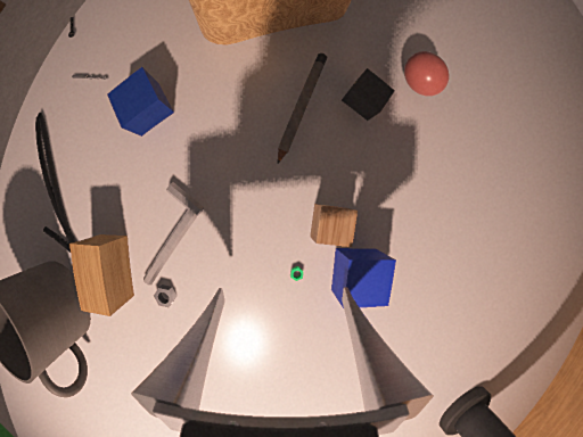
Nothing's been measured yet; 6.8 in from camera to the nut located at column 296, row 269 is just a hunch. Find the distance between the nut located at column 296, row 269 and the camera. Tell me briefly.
About 7.6 in from the camera.
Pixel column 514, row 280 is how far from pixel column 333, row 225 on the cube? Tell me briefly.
It comes to 10.5 in.
